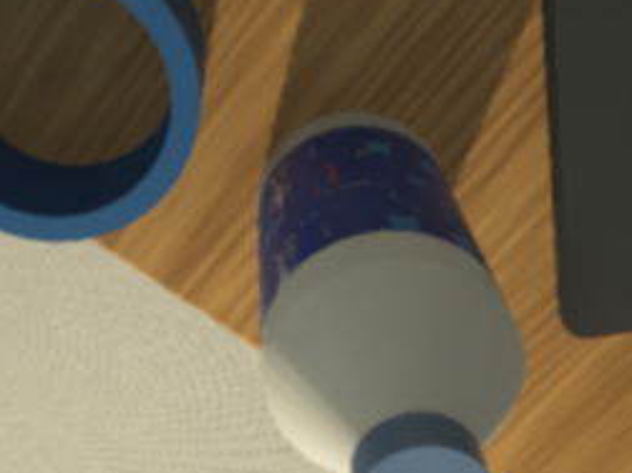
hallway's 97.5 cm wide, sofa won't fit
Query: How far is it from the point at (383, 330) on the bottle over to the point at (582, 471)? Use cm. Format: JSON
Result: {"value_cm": 22.4}
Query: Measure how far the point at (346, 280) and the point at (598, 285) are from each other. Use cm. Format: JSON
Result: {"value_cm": 16.5}
